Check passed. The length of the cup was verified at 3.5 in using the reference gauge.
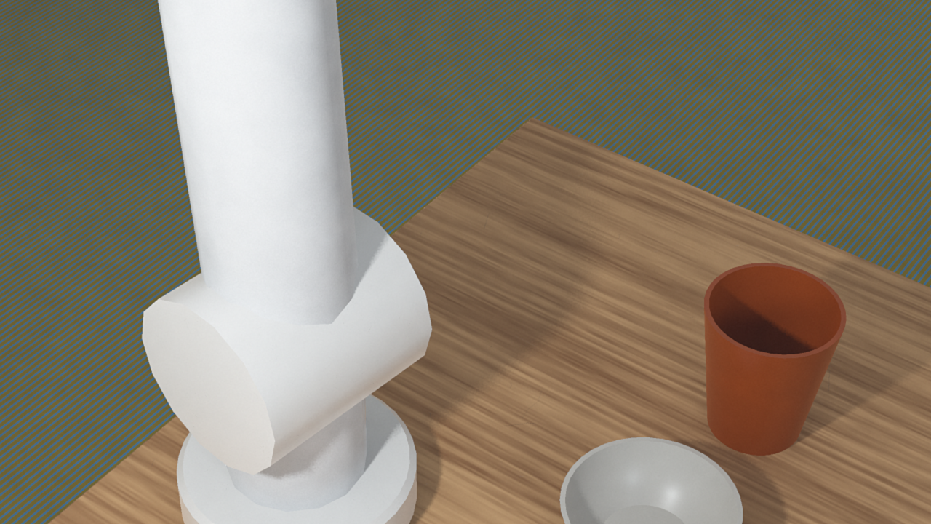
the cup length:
3.5 in.
